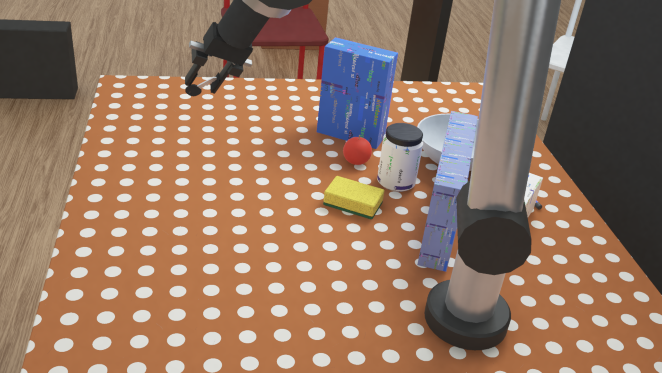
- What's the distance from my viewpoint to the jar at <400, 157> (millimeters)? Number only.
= 1386
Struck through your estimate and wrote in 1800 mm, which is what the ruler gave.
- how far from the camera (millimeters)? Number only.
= 1800
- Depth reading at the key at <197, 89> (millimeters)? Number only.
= 1265
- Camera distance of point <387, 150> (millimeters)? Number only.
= 1813
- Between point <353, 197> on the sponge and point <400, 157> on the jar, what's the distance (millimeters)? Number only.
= 165
